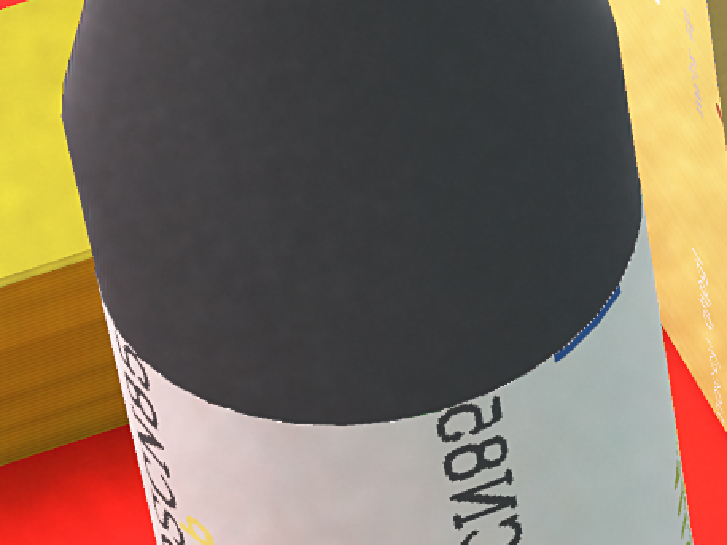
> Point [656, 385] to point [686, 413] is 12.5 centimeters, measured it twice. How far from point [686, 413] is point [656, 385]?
Point [656, 385] and point [686, 413] are 12.5 centimeters apart.
